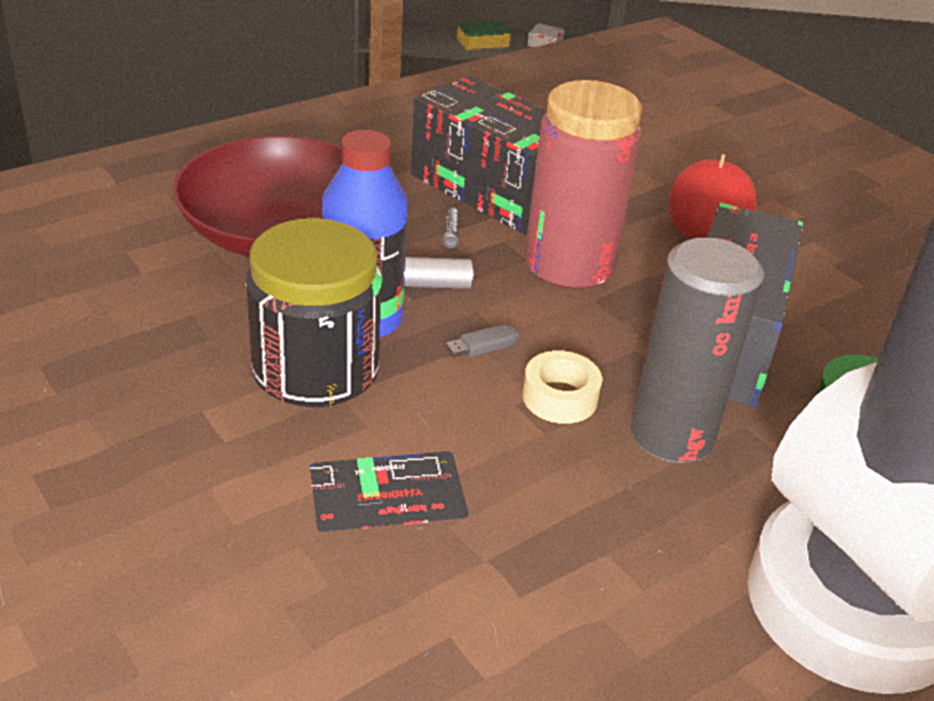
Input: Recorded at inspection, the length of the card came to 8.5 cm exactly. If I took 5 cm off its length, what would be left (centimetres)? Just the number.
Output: 3.5
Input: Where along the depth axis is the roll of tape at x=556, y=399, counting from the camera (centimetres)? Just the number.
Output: 68.1
